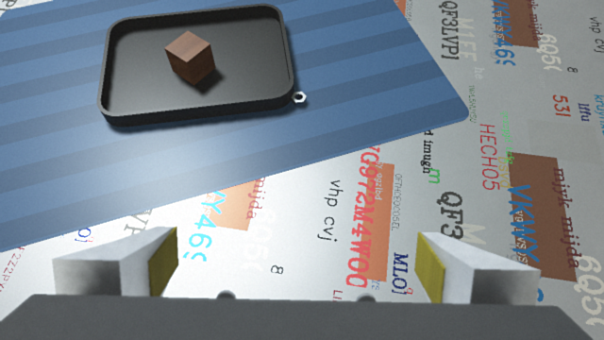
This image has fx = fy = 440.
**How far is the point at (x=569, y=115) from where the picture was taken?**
16.4 inches

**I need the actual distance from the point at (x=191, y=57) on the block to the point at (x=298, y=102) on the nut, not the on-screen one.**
4.4 inches

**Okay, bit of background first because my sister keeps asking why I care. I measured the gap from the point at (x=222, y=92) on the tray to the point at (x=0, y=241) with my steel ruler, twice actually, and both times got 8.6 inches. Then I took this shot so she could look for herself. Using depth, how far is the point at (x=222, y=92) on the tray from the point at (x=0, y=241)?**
8.6 inches

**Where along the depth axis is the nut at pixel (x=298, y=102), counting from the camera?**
15.9 inches

